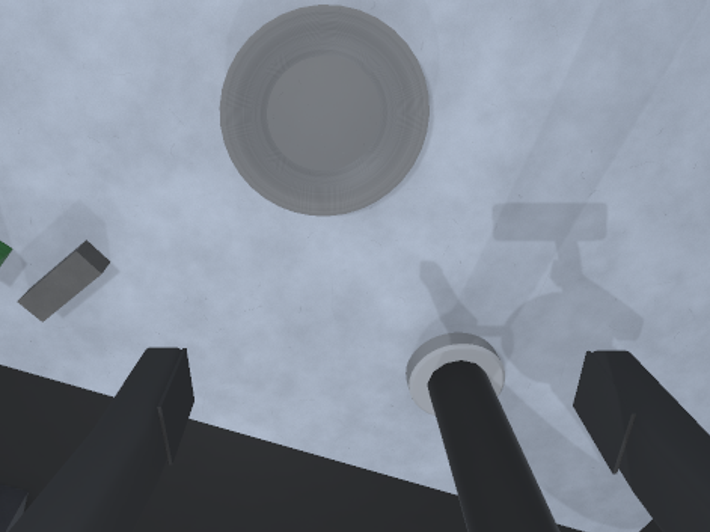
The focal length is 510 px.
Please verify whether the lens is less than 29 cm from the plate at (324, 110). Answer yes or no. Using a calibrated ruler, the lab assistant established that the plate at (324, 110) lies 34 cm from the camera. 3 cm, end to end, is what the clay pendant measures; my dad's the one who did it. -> No
